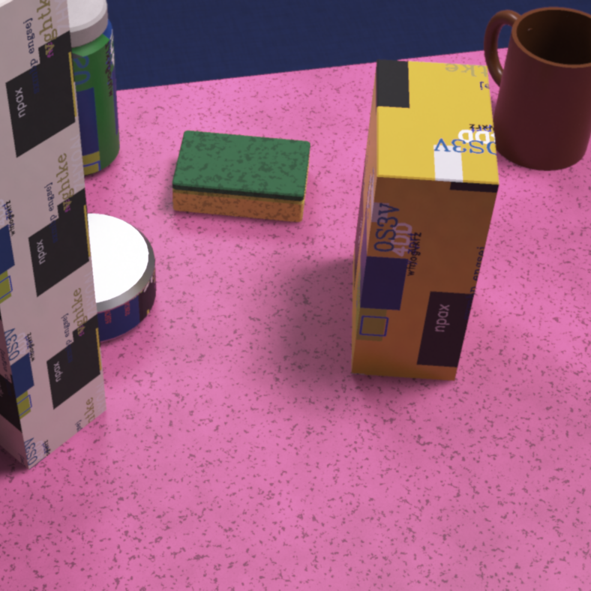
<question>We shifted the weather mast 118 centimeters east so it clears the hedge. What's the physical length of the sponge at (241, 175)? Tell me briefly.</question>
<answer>8.7 centimeters or so.</answer>
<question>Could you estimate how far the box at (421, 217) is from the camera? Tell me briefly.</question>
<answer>Its depth is about 64.1 centimeters.</answer>
